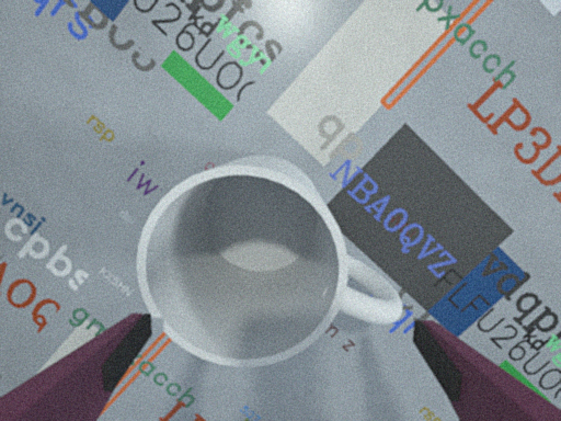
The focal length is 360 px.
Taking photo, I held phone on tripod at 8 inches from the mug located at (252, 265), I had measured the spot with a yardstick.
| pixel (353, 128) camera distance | 8 inches. |
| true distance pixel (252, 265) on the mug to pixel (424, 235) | 4 inches. |
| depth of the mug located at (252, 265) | 8 inches. |
